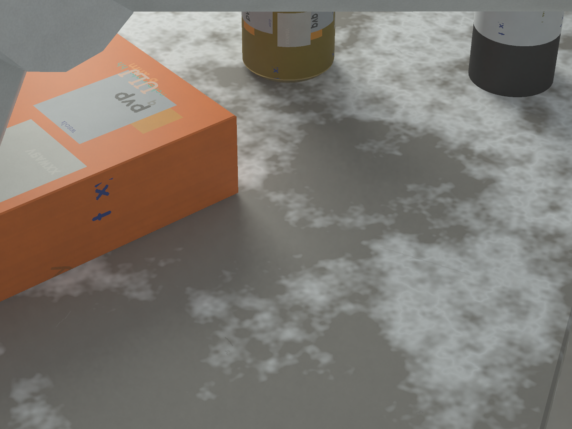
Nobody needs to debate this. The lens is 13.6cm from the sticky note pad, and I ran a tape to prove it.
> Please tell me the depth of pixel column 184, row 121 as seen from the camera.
Around 70.9cm.
